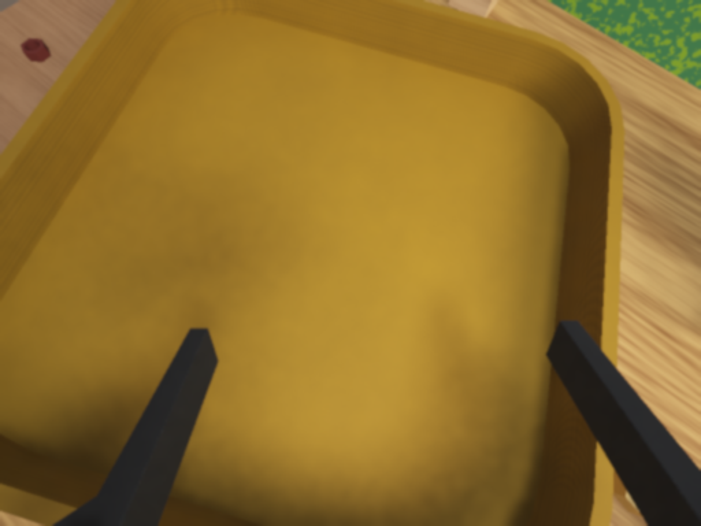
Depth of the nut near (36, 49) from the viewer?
About 0.232 meters.
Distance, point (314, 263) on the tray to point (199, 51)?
About 0.172 meters.
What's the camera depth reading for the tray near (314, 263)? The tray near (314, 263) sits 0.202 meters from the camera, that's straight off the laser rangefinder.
0.202 meters.
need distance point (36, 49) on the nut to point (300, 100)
About 0.171 meters.
